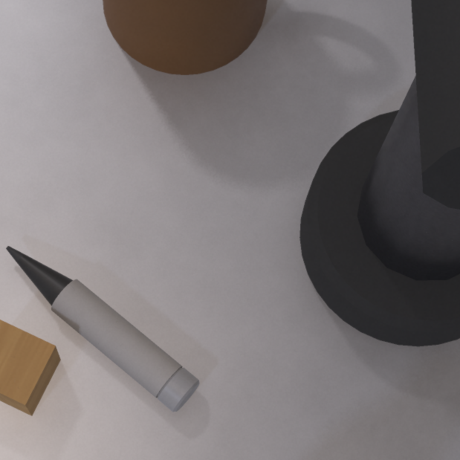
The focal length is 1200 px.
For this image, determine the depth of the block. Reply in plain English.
Relative to the camera, the block sits at a depth of 19.8 inches.
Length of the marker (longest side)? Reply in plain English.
The longest visible dimension of the marker is 4.2 inches.
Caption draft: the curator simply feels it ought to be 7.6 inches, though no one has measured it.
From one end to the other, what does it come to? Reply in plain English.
The longest visible dimension of the marker is 4.2 inches.
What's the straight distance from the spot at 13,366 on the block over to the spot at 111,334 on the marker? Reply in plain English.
Going straight from the spot at 13,366 on the block to the spot at 111,334 on the marker covers 1.8 inches.
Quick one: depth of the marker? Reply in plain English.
In camera coordinates, the marker has a depth of 20.3 inches.
